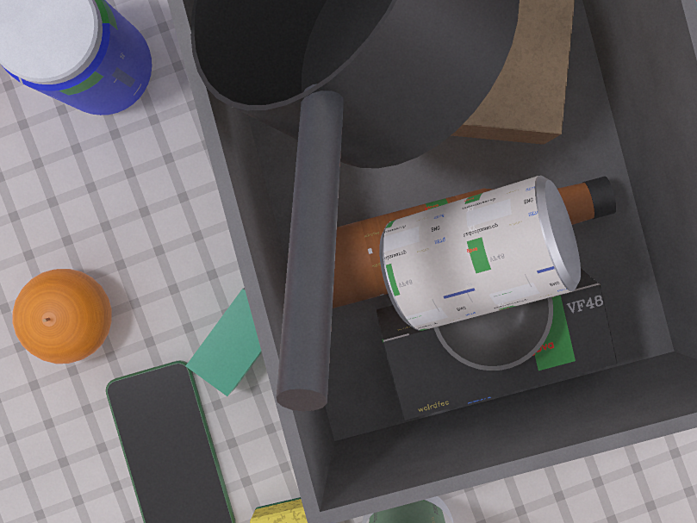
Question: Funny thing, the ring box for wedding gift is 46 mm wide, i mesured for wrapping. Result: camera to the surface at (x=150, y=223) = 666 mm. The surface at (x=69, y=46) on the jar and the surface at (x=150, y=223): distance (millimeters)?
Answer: 155

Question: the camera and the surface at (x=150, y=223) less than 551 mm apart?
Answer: No.

